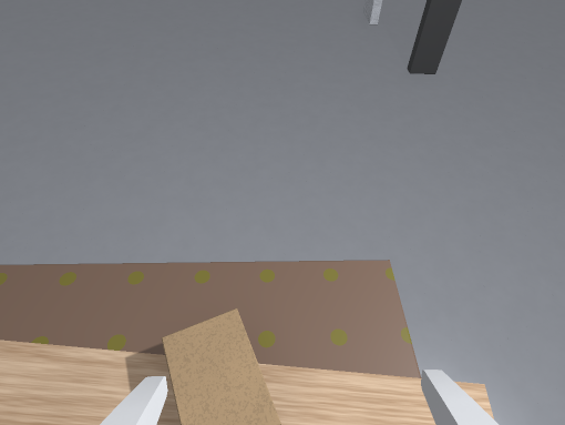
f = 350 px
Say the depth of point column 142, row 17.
It's roughly 239.4cm from the lens.

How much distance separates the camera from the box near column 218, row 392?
It's about 23cm away.

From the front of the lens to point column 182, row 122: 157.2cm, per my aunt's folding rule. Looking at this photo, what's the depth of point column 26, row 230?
115.7cm.

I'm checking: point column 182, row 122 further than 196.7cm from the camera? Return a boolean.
false

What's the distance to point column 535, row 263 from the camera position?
The depth is 110.1cm.

